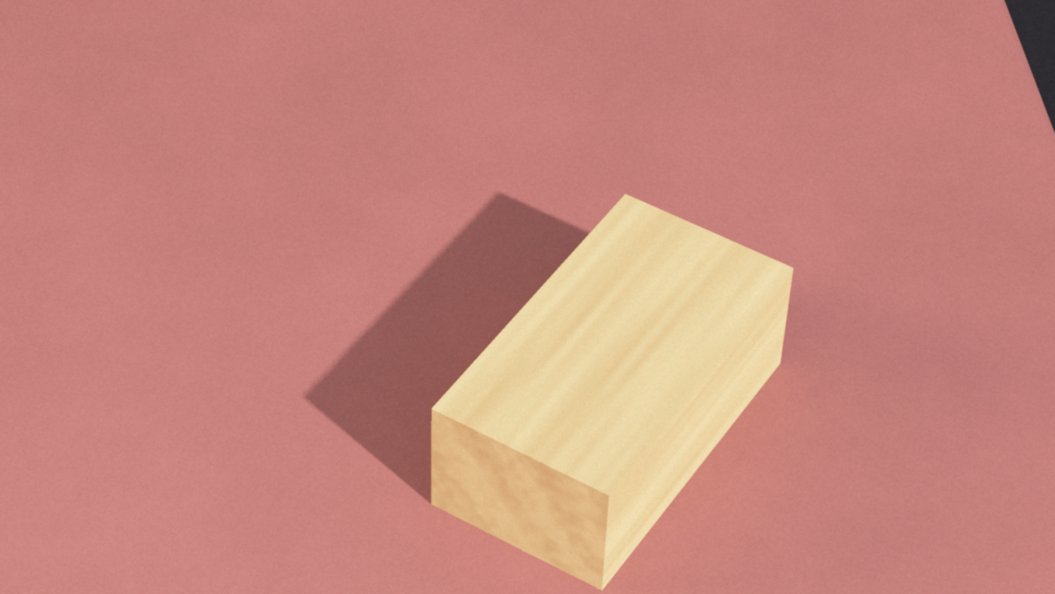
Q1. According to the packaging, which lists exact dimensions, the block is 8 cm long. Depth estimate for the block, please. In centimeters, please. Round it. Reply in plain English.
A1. Depth: 52 cm.

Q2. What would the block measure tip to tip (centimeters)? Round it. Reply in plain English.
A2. It's 8 cm long.

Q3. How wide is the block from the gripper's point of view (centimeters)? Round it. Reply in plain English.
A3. 5 cm

